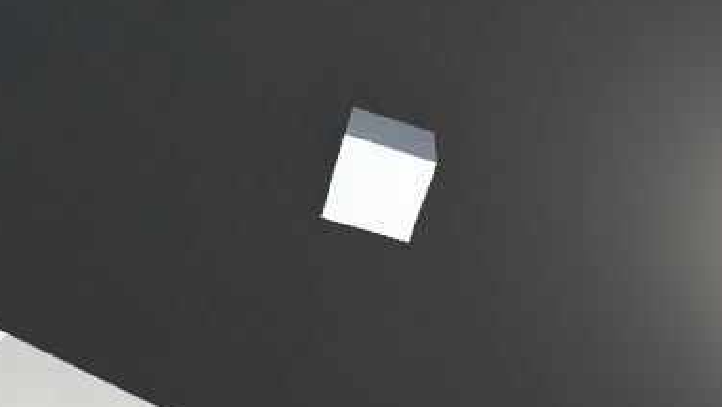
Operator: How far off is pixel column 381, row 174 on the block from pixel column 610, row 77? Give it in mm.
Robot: 92 millimetres
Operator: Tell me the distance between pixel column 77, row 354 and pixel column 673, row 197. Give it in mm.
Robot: 268 millimetres
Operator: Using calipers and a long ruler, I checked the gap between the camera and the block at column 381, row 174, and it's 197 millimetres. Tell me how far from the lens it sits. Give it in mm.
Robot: 197 millimetres
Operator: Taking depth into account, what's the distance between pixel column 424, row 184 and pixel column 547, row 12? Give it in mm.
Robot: 73 millimetres
